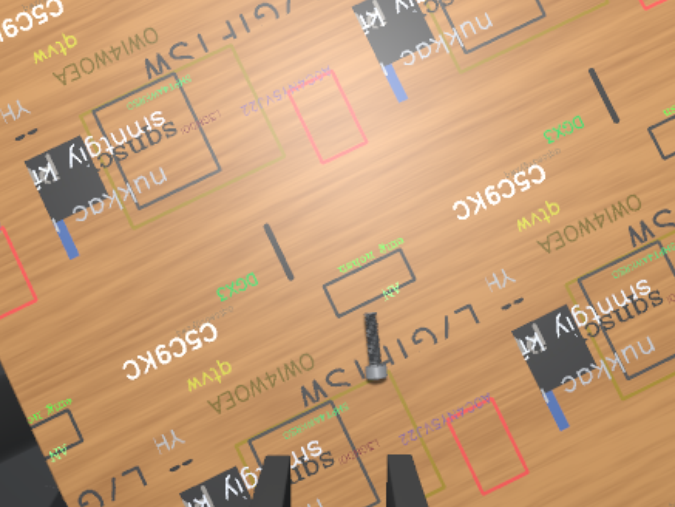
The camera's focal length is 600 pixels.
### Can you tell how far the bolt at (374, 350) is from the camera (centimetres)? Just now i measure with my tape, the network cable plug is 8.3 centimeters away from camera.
43

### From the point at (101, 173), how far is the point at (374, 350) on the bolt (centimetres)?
23.9

